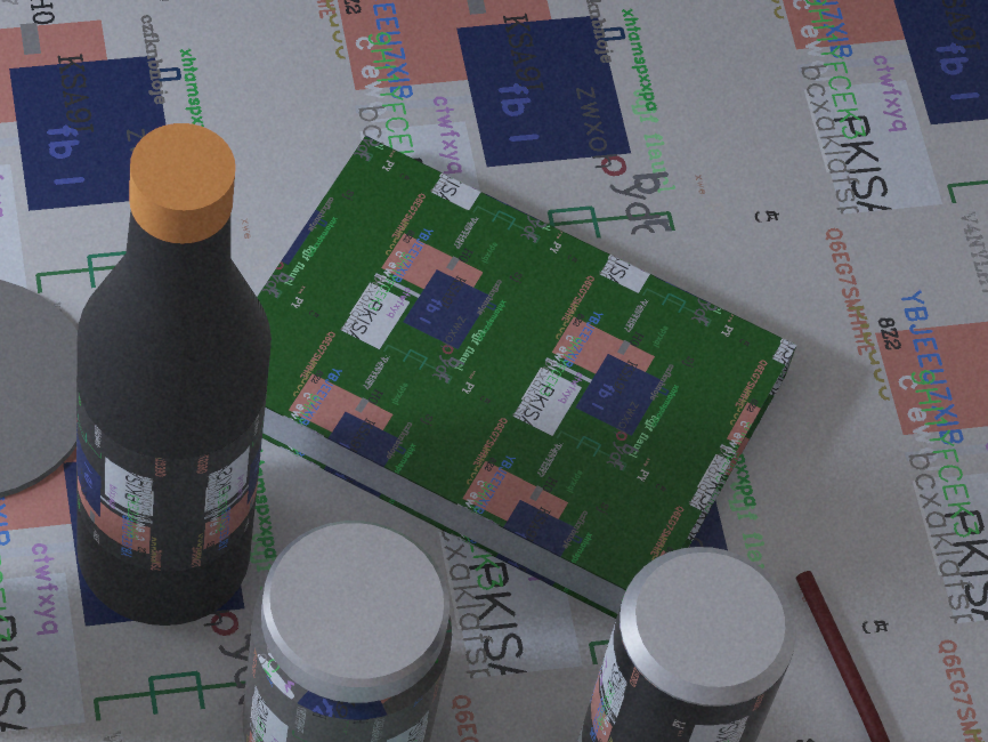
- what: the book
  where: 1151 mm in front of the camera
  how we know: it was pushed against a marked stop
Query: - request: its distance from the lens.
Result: 1151 mm
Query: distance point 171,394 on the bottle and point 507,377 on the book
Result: around 193 mm
